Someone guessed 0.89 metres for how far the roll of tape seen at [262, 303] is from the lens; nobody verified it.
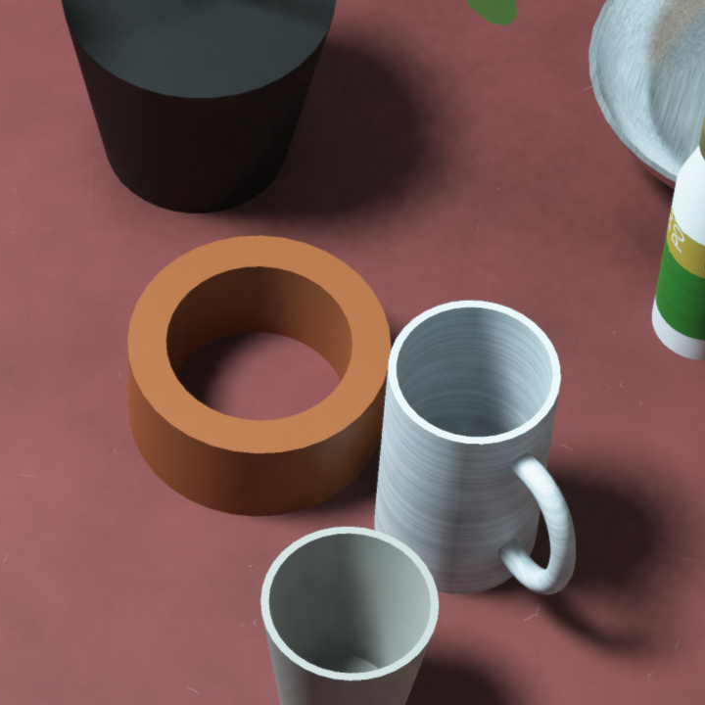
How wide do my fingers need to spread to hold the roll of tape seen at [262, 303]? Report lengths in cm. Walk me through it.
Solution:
Distance from the camera ≈ 160.0 cm
Edge pixels: (128, 376), (387, 376)
Span in pixels = 387 - 128 = 259 px
Focal length ≈ 3950 px
True span = distance from the camera × span in pixels / focal length = 160.0 × 259 / 3950 = 10.5 cm
